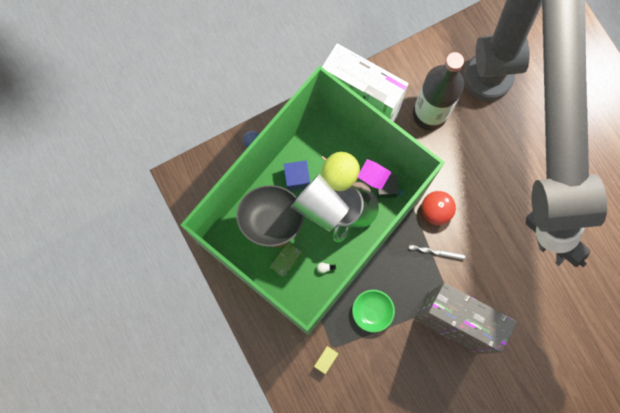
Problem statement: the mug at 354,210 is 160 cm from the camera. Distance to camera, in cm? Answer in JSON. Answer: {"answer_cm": 160}
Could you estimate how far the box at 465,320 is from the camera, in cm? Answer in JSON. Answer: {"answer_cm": 136.9}
